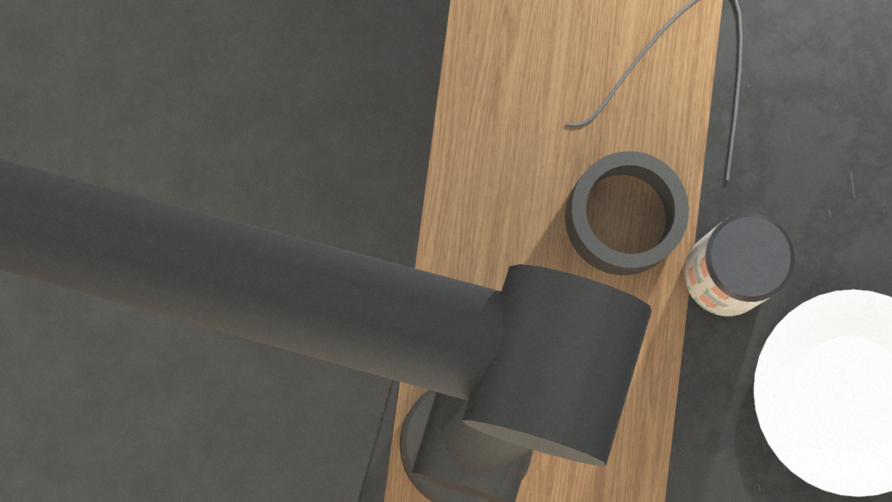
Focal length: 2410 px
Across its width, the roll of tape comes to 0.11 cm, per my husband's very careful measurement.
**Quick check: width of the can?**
0.07 m

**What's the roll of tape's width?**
That 0.11 cm doesn't fit this picture. I'd estimate 0.11 m.

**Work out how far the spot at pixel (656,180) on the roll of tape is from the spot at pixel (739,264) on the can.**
0.13 m

